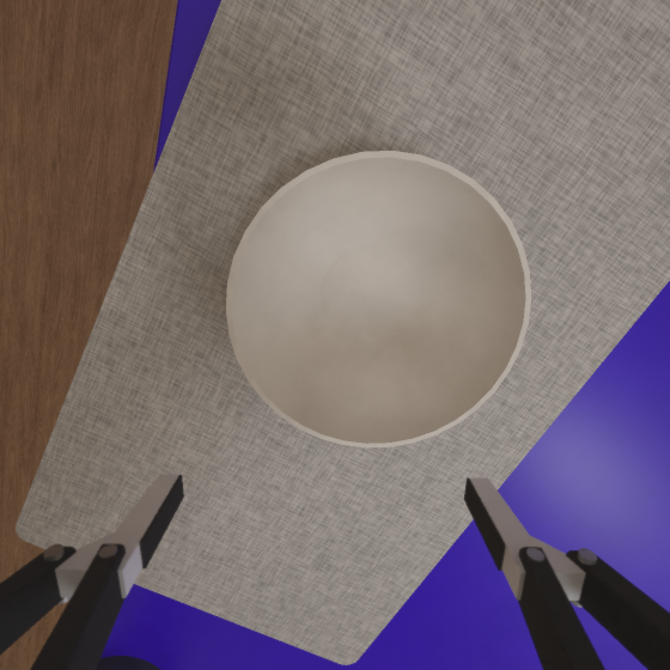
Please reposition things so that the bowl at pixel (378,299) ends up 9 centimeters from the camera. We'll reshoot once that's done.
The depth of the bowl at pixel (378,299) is 27 centimeters.
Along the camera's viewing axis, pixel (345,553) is 34 centimeters out.
